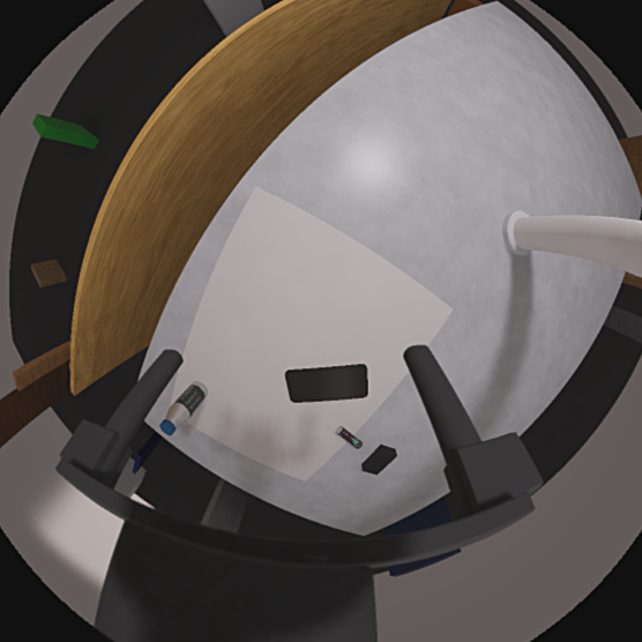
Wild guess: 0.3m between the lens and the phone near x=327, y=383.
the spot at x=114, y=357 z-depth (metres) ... 0.556
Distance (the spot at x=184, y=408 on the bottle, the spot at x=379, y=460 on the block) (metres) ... 0.441
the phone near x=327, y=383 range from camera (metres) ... 0.442
